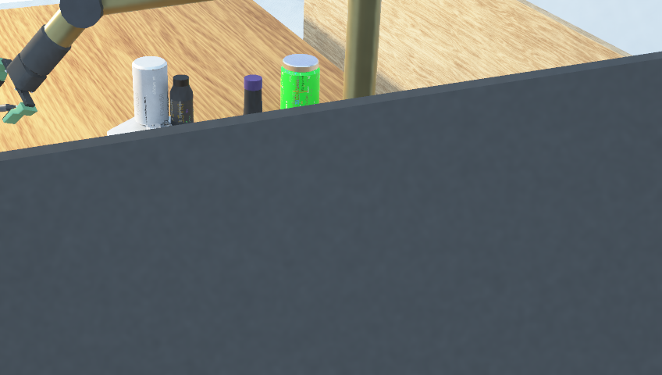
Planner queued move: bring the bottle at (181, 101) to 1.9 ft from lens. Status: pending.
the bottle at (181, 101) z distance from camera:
6.9 ft.
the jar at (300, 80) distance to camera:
7.7 ft.
